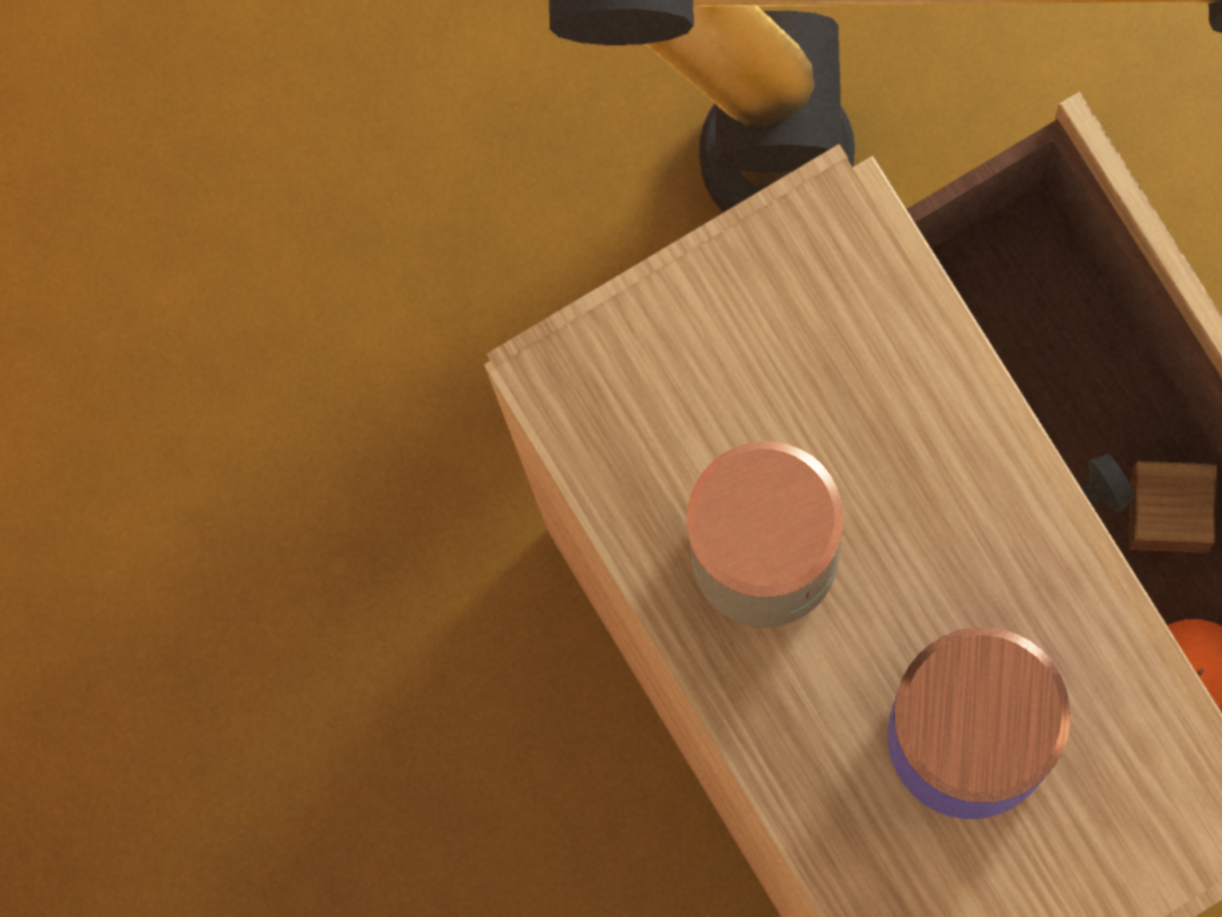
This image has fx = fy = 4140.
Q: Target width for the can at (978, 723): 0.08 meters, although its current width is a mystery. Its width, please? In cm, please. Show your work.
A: Distance from the camera ≈ 173.5 cm
Endpoints: (897, 696), (1061, 751)
Apparent size = √((1061 − 897)² + (751 − 696)²) = 173 px
True size = distance from the camera × apparent size / focal length = 173.5 × 173 / 4140 = 7.3 cm
